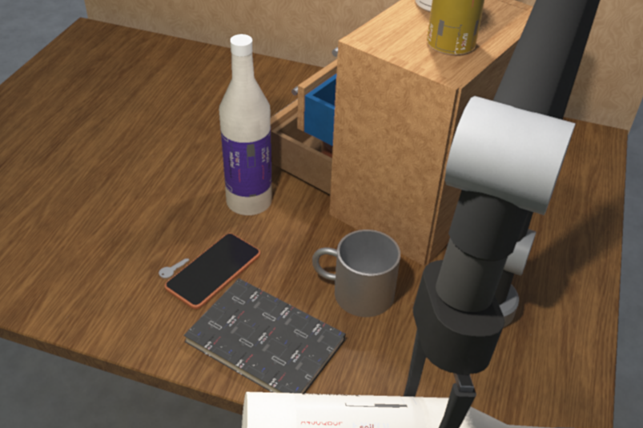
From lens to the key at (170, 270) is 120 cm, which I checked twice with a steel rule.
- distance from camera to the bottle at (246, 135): 118.5 cm
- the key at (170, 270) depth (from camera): 120 cm
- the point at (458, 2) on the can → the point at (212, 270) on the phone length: 55.8 cm
